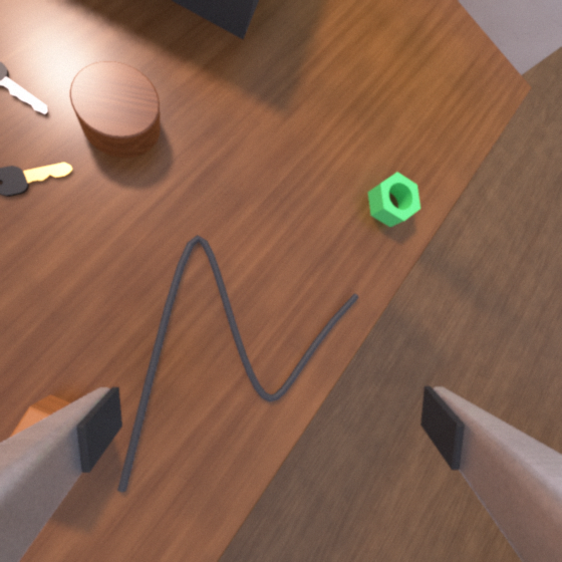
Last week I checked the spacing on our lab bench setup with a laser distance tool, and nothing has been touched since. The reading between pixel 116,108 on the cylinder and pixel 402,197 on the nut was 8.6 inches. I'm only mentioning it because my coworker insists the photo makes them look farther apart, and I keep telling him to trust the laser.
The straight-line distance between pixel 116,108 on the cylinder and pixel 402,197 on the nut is 8.6 inches.
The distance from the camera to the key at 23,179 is 8.3 inches.
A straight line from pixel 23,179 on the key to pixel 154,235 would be 3.2 inches long.
